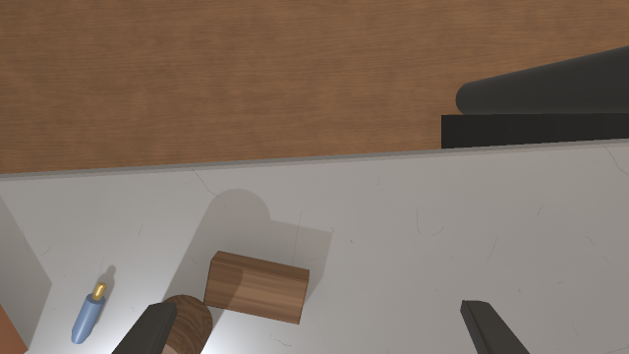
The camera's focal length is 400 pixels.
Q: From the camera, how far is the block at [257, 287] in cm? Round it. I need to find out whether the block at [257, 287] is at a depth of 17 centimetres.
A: 23
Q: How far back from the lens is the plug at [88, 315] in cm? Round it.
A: 25
